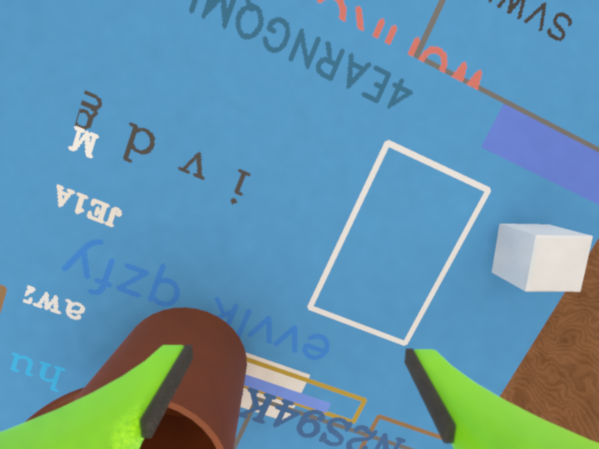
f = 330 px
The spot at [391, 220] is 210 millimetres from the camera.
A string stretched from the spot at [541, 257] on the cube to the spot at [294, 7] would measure 197 millimetres.
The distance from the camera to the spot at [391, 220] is 210 millimetres.
